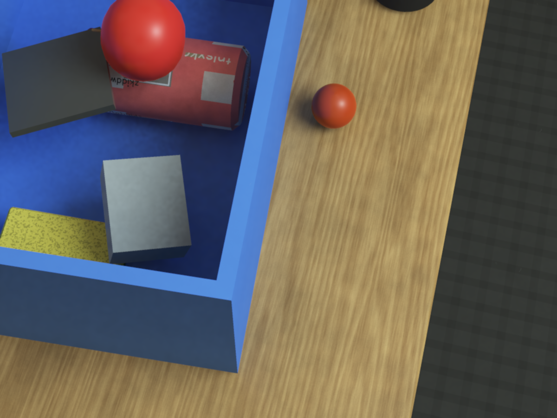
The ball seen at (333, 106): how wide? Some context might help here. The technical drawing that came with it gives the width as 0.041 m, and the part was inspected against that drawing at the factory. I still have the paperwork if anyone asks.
0.041 m
